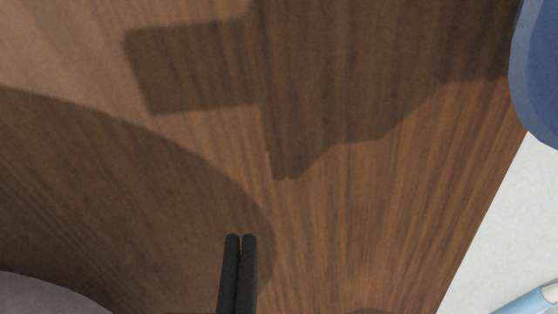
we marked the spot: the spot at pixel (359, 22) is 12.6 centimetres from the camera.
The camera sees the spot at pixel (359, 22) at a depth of 12.6 centimetres.
